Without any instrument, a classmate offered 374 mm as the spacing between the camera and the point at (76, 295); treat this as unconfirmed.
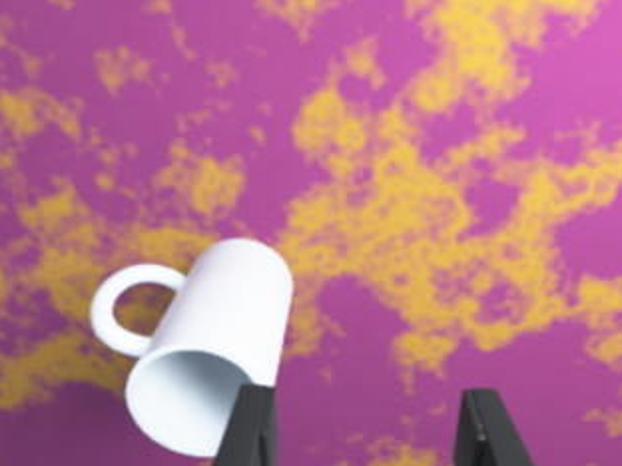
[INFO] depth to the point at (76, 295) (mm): 368
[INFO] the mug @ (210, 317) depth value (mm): 260
